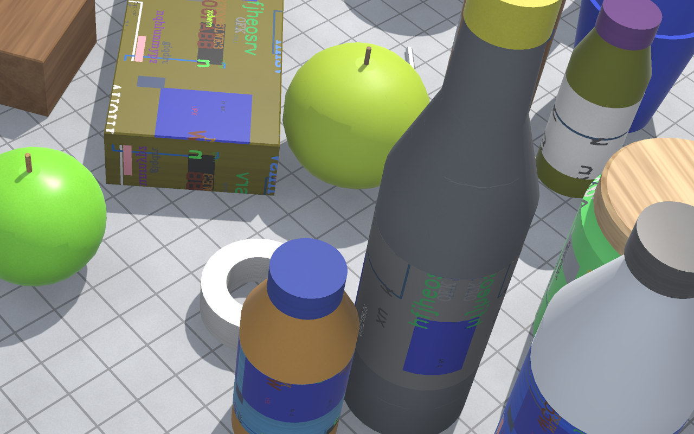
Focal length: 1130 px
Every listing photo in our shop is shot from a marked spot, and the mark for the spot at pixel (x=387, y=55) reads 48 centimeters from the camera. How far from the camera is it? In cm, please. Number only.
48
